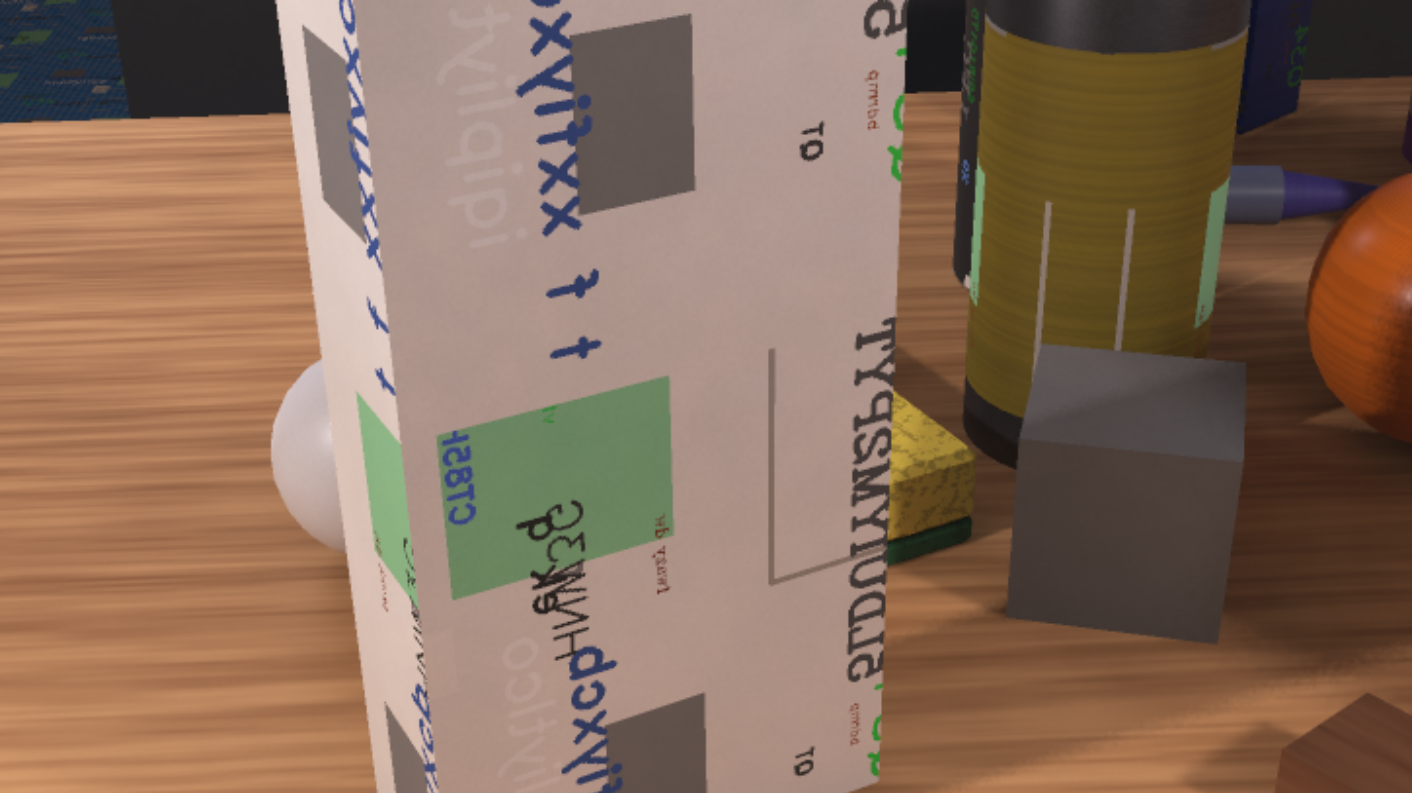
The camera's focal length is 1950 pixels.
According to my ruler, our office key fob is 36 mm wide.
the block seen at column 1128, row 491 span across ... 45 mm.
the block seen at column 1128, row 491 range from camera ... 408 mm.
